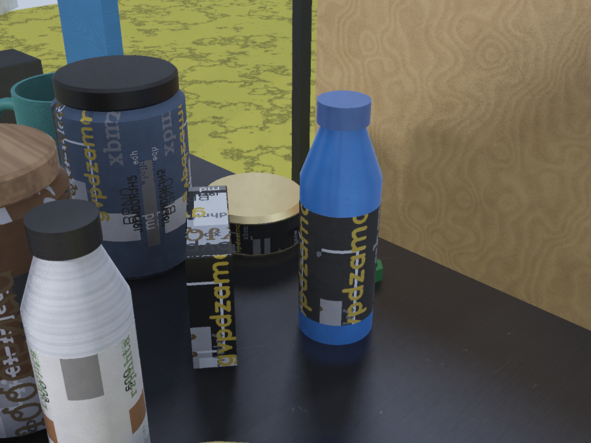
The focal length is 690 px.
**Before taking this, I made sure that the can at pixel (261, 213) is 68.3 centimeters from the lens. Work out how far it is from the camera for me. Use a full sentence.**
The scene depth at the can at pixel (261, 213) is 68.3 centimeters.

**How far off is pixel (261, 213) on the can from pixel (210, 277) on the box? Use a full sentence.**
In the real scene, pixel (210, 277) on the box and pixel (261, 213) on the can are separated by 18 centimeters, point to point.

